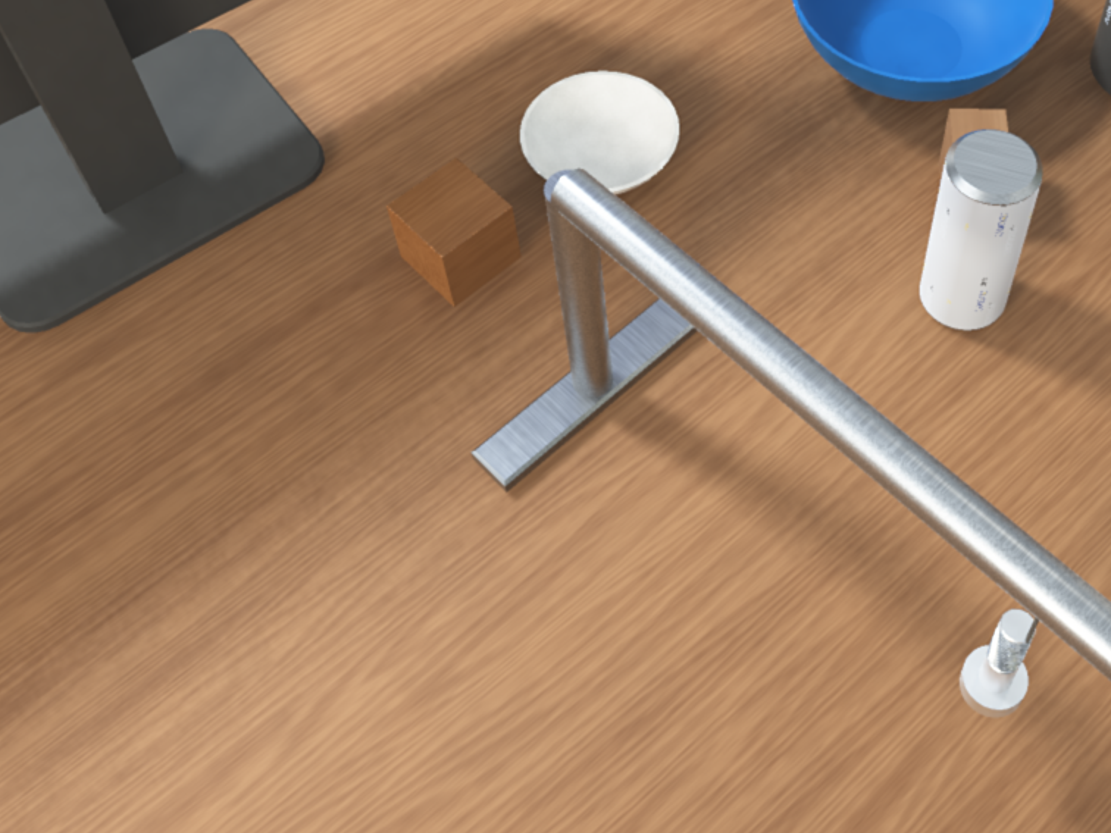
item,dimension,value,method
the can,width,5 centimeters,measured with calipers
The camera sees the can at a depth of 79 centimeters.
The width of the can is 5 centimeters.
